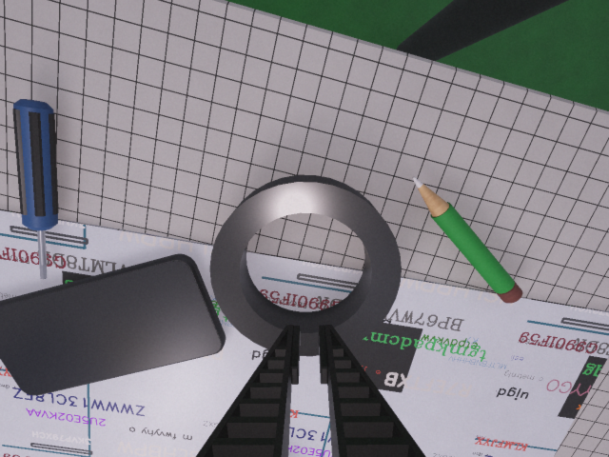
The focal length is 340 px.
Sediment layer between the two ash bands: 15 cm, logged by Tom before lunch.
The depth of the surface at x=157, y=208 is 20.8 cm.
